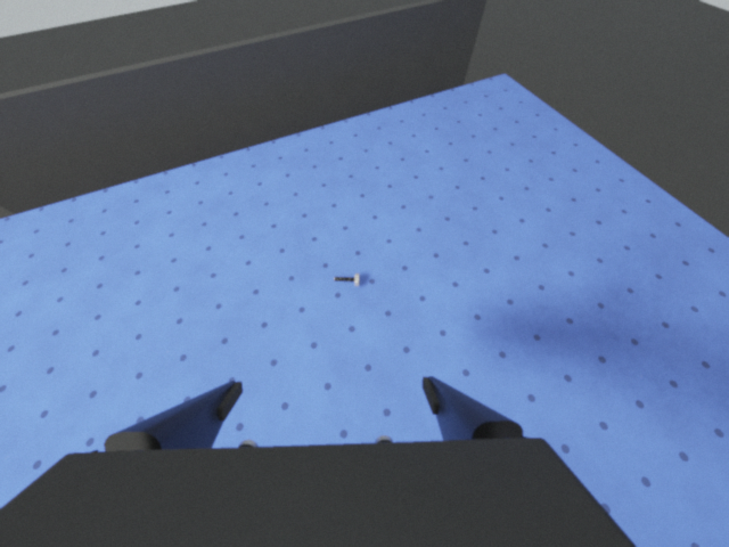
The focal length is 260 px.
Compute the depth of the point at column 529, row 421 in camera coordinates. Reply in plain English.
That's 290 mm.
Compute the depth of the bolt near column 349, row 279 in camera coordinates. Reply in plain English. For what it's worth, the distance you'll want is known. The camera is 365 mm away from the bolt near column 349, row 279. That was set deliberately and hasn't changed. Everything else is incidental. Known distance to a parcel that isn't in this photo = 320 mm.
According to the information above, 365 mm.
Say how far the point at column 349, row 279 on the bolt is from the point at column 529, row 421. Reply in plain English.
Straight line: 268 mm.
